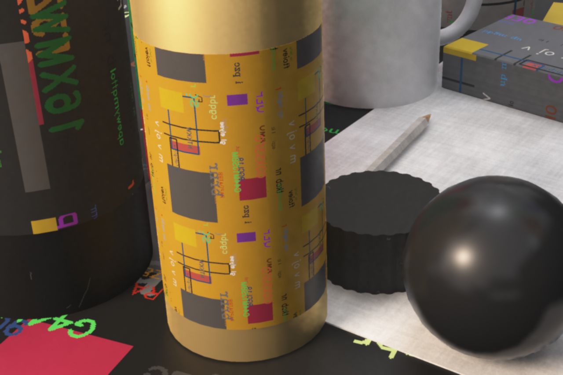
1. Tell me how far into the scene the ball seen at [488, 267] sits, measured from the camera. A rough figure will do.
Roughly 31 centimeters
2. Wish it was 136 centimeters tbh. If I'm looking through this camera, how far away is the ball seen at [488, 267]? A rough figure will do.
Roughly 31 centimeters
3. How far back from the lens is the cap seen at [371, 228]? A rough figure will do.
Roughly 38 centimeters
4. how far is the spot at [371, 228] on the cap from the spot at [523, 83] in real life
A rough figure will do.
Roughly 20 centimeters
